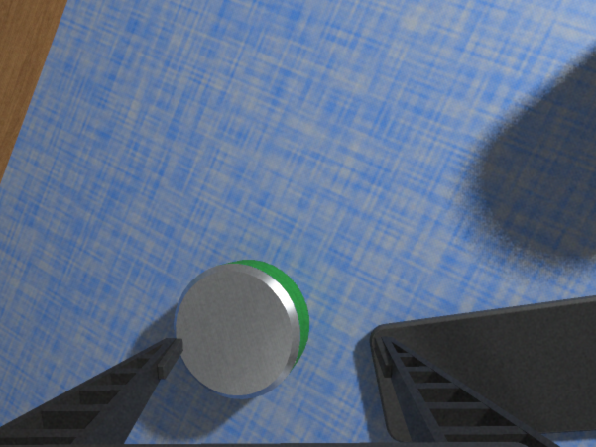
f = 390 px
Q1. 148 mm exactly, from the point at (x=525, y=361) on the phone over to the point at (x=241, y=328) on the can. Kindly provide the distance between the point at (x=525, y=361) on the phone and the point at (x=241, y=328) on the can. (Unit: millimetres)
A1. 148 mm.

